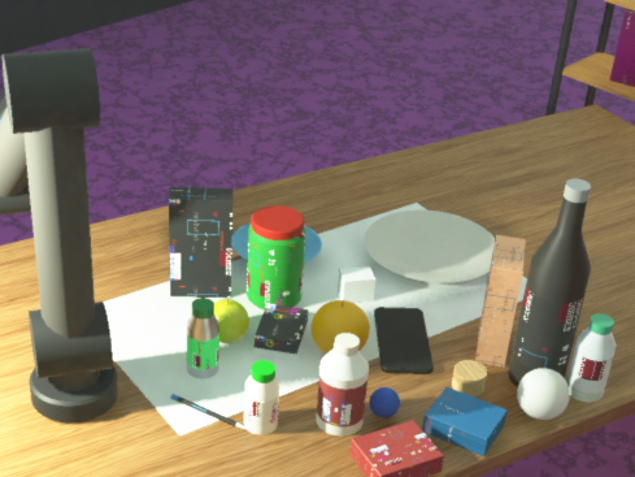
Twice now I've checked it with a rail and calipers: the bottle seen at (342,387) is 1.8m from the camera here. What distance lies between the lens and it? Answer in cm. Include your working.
Distance from the camera = 180.0 cm (from the question)
Answer: 180.0 cm
